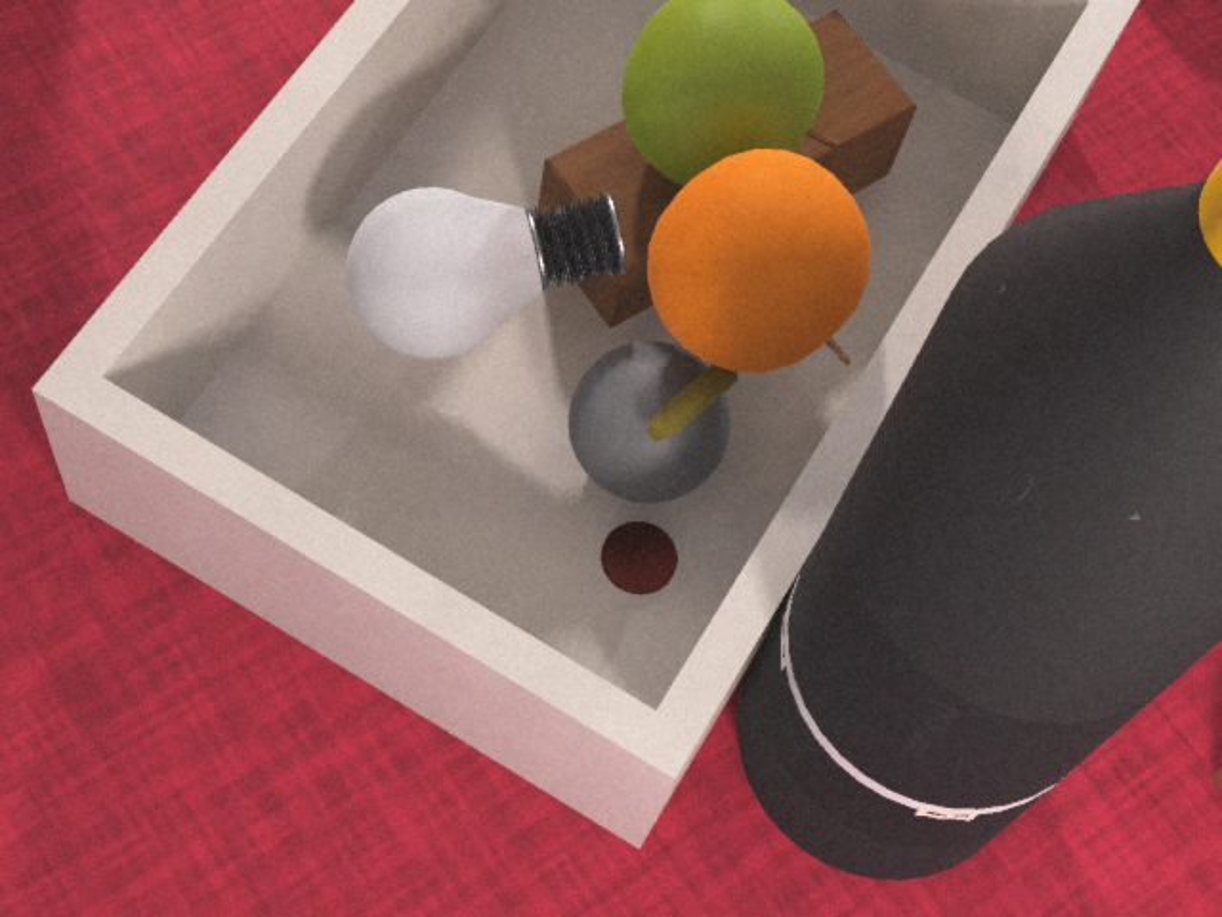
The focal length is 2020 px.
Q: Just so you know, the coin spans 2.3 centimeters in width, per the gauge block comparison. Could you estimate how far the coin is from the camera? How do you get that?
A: Real size = 2.3 cm (your figure)
Opposite edges: (602, 557), (676, 557)
Size in the image = 676 - 602 = 74 px
Distance from the camera = focal length · real size / size in the image = 2020 · 2.3 / 74 = 62.8 cm
